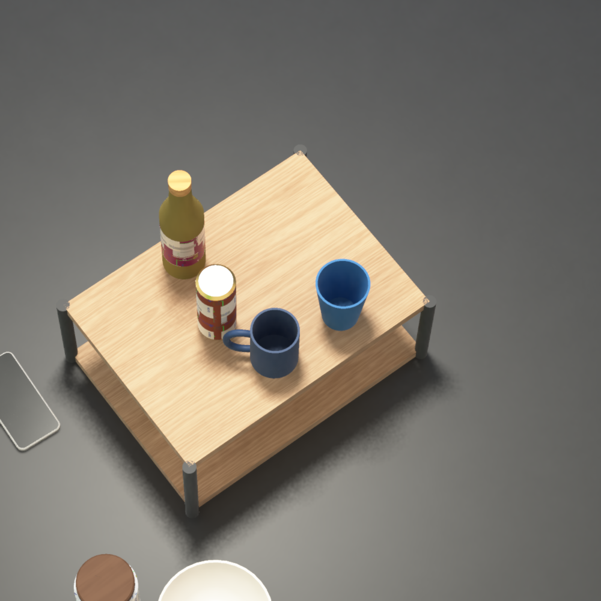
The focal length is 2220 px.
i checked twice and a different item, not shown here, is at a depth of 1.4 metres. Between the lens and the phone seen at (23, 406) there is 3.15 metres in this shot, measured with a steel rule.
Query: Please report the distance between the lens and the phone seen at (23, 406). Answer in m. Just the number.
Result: 3.15
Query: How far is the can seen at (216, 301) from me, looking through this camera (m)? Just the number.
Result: 2.9
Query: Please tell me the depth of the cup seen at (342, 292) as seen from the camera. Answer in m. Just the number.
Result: 3.03
